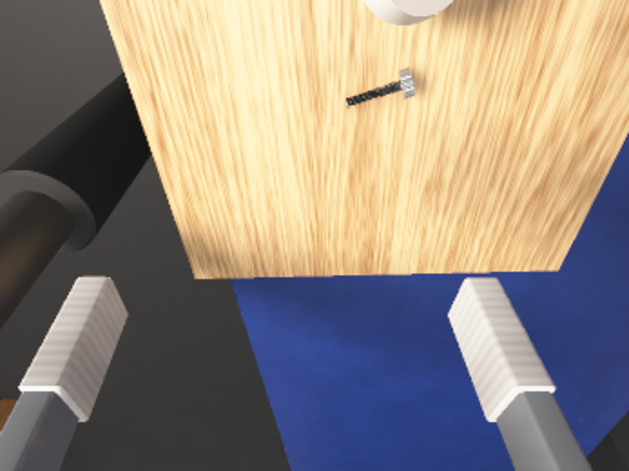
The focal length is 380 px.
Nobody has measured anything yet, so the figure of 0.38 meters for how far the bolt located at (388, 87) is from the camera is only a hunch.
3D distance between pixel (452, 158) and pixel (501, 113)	0.045 meters
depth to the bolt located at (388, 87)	0.262 meters
